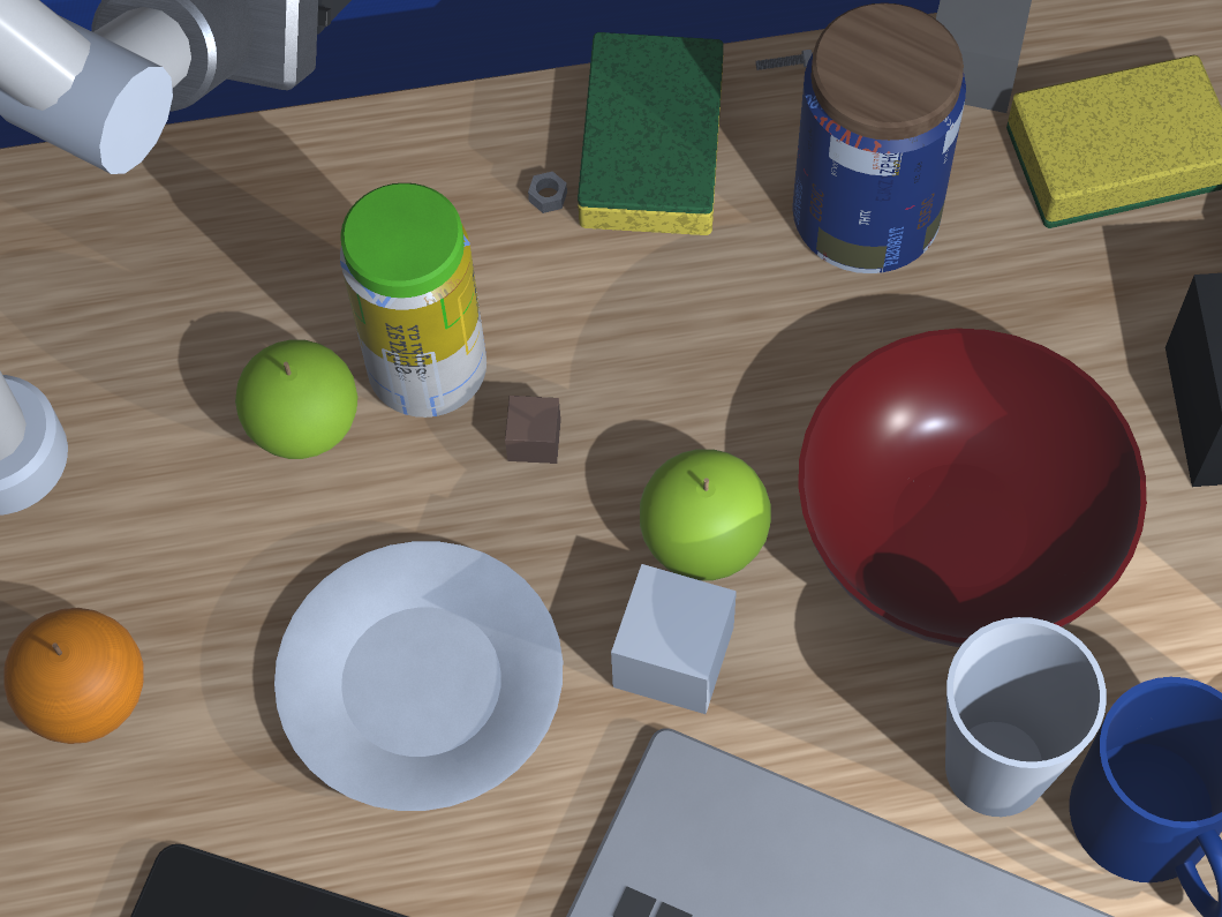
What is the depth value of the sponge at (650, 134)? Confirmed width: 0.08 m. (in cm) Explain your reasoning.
Real size ≈ 8.0 cm, as given
Endpoints: (584, 129), (718, 138)
Size in the image = sqrt((718 - 584)^2 + (138 - 129)^2) = 134 px
Focal length ≈ 2340 px
Distance from the camera = focal length * real size / size in the image = 2340 * 8.0 / 134 = 139.7 cm
